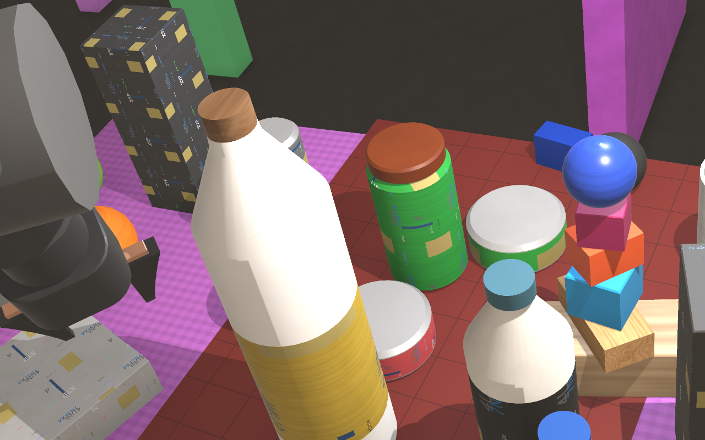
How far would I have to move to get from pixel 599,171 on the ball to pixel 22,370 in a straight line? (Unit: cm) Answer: approx. 50.1cm
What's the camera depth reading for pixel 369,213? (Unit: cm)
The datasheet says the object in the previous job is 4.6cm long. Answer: approx. 92cm
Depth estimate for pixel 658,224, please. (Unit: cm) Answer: approx. 83.3cm
